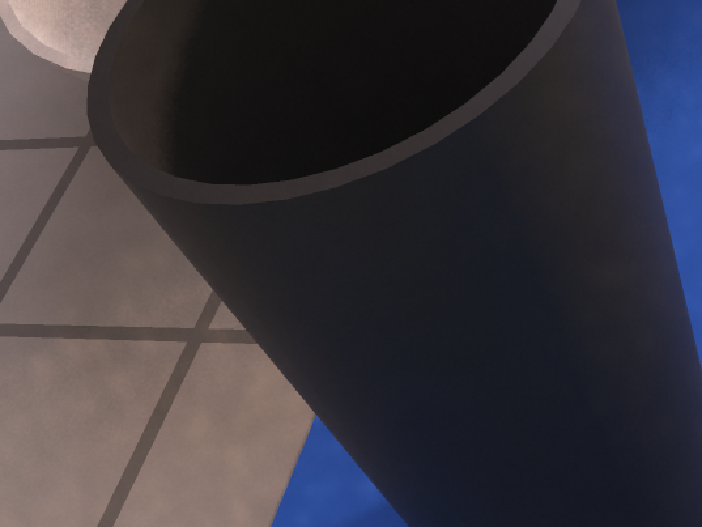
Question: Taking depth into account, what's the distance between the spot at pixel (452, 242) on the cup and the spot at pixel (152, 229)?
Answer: roughly 0.189 m

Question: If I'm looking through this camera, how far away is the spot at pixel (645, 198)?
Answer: Approximately 0.222 m.

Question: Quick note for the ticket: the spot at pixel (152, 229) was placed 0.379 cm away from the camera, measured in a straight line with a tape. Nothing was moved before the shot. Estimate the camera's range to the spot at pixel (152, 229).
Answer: I think there's been a mix-up: it looks like 0.379 m, not 0.379 cm.

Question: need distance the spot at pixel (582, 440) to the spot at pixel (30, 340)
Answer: Estimated: 0.169 m.

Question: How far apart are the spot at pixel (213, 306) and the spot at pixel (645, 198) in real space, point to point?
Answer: Just about 0.149 m.

